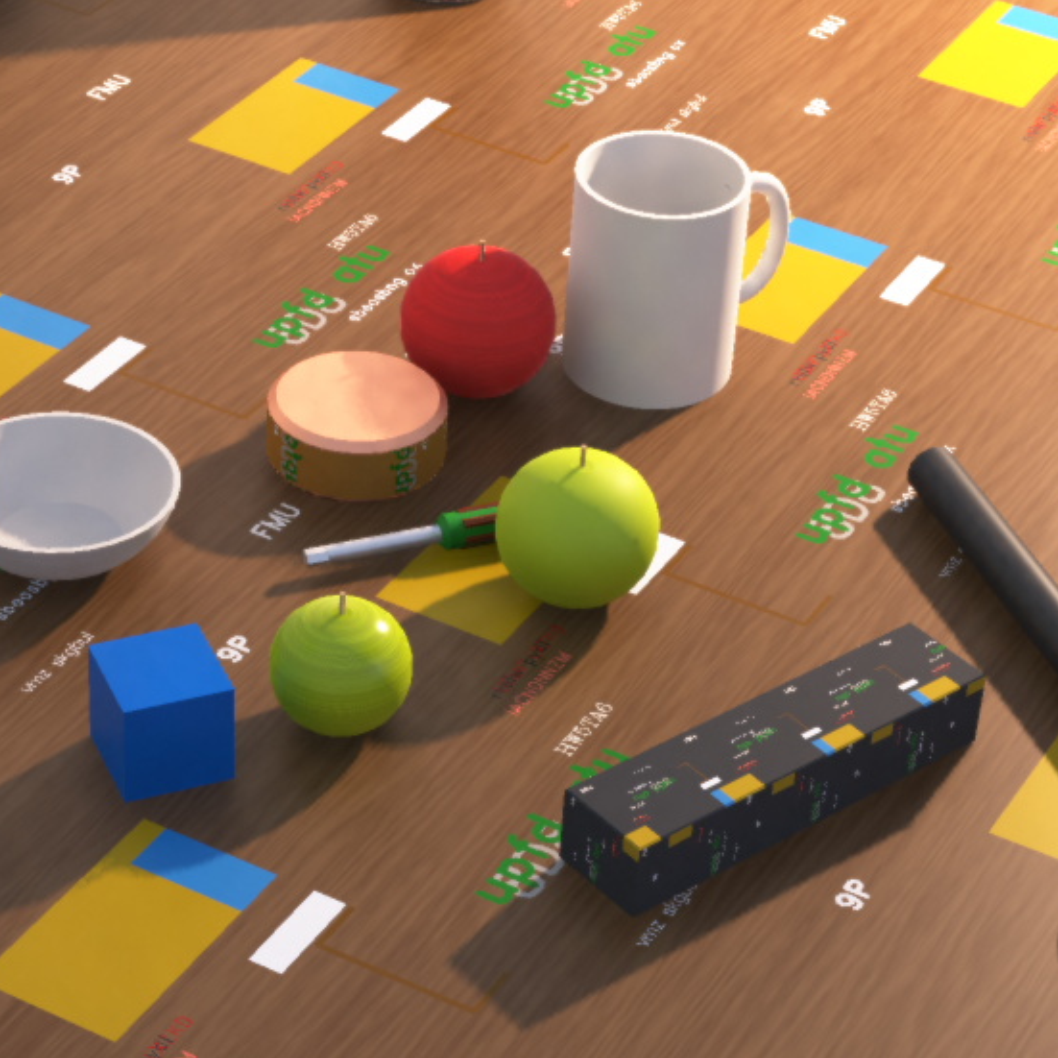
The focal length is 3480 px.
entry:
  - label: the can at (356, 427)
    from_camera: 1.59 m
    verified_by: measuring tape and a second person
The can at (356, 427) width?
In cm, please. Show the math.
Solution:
Distance ≈ 159.0 cm, as given
Endpoints: (267, 427), (446, 427)
Size in pixels = 446 - 267 = 179 px
True size = distance · size in pixels / focal length = 159.0 · 179 / 3480 = 8.2 cm
